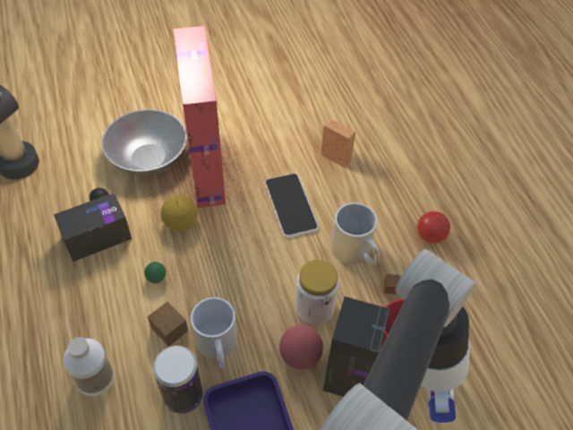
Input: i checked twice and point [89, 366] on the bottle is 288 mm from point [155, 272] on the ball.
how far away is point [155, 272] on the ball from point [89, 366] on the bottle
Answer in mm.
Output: 288 millimetres
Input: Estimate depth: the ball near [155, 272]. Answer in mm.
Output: 1493 millimetres
